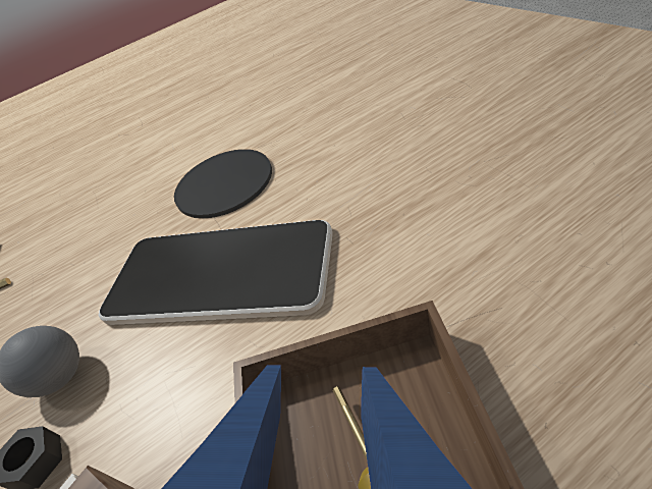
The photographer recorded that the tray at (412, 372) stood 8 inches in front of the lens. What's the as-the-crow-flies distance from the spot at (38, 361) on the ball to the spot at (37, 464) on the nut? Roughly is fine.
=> I get 2 inches.
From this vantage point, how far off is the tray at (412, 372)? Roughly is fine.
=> 8 inches.
